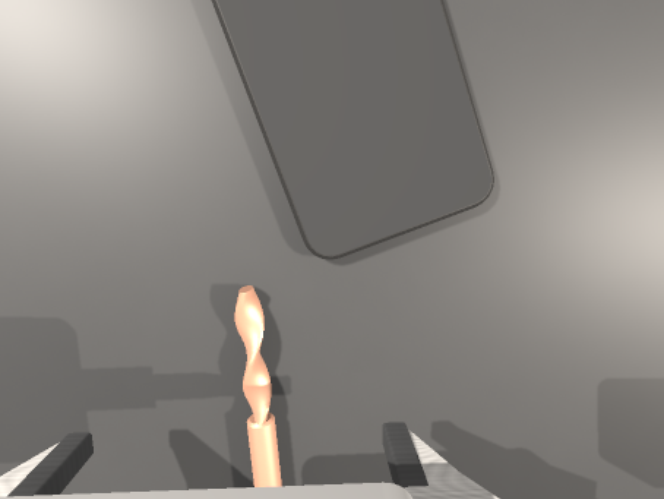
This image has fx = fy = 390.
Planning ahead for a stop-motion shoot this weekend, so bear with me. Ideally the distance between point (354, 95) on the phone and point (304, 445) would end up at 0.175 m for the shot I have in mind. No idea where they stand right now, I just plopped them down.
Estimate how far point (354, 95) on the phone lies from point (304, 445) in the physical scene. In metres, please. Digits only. 0.144
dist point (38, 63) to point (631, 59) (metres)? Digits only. 0.224
